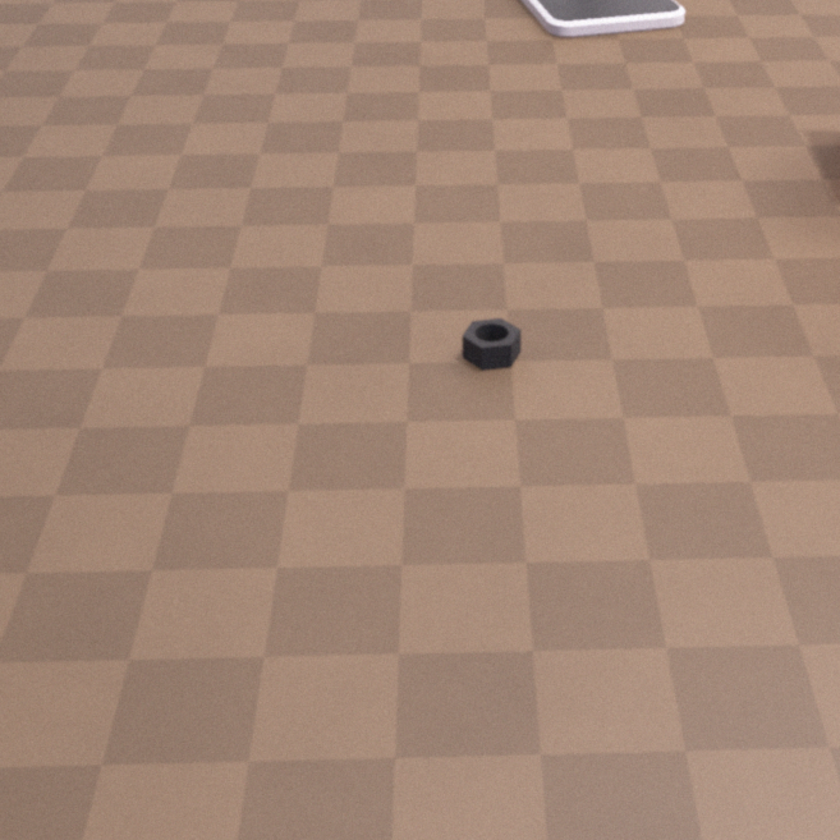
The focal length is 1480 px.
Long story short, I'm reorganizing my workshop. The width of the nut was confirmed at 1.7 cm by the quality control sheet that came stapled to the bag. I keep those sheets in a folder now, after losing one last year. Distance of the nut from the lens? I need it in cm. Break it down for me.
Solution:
Real span ≈ 1.7 cm (your figure)
Opposite edges: (463, 344), (519, 344)
Apparent span = 519 - 463 = 56 px
Depth = focal length · real span / apparent span = 1480 · 1.7 / 56 = 44.9 cm
